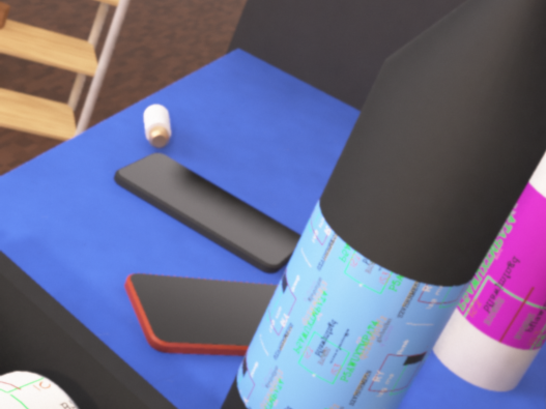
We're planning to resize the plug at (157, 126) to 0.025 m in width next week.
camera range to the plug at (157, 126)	0.818 m
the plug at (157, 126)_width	0.021 m
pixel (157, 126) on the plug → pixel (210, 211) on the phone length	0.11 m
